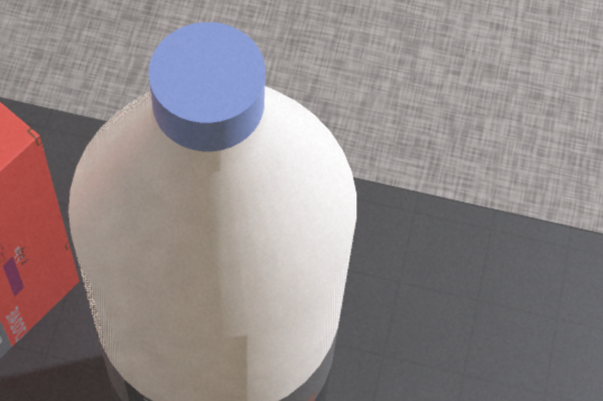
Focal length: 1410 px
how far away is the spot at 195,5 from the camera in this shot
184.5cm
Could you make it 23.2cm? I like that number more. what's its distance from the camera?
184.5cm
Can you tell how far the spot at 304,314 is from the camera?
42.4cm
